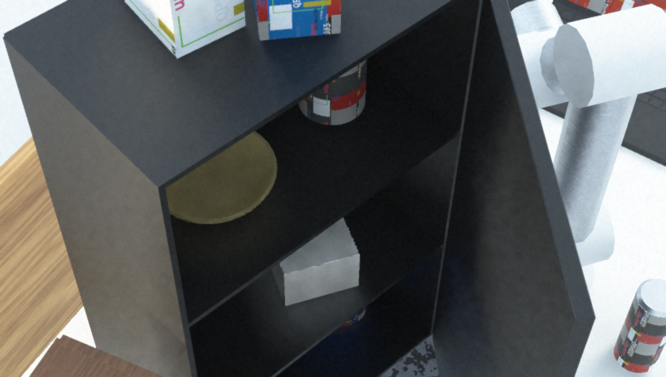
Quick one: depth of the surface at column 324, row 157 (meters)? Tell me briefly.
Roughly 1.052m.
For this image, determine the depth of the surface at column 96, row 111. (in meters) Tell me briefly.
I'd estimate 0.831m.
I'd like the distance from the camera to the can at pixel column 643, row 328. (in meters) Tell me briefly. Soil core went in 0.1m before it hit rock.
Its depth is about 1.267m.
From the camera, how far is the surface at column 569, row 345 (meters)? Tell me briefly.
About 0.746m.
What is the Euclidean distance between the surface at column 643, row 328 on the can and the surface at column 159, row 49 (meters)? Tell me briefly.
About 0.686m, straight-line.
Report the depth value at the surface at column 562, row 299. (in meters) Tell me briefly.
Around 0.748m.
